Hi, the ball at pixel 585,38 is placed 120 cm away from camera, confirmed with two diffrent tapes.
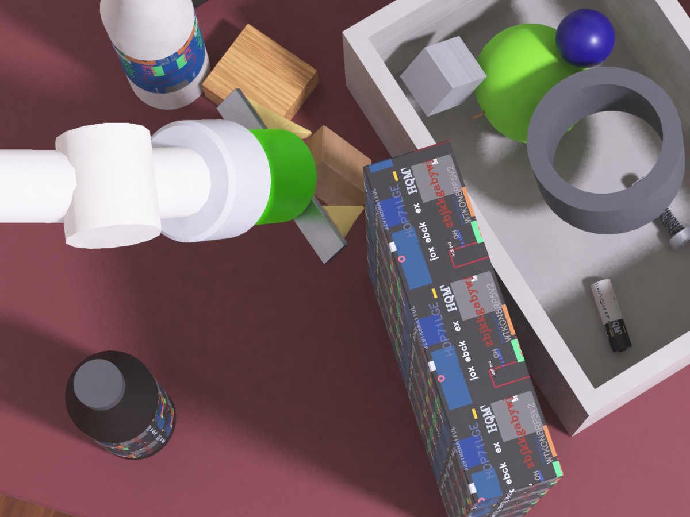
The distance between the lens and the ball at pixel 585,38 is 120 cm.
